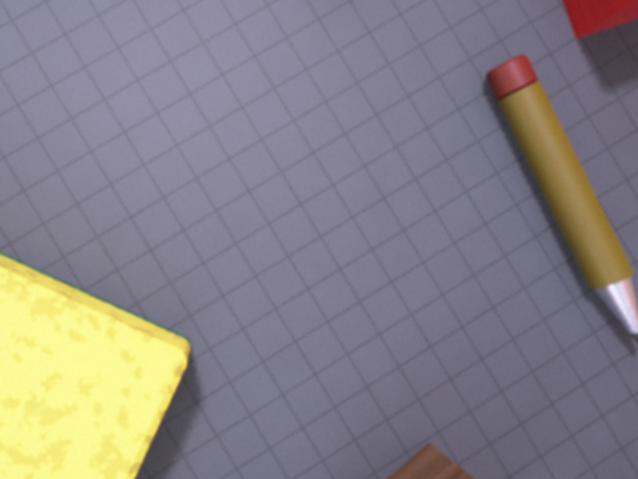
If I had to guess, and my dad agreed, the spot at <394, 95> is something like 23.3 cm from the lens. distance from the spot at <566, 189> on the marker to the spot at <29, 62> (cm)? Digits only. 16.9
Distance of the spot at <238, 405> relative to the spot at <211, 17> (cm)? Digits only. 12.2
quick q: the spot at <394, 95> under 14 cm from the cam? no
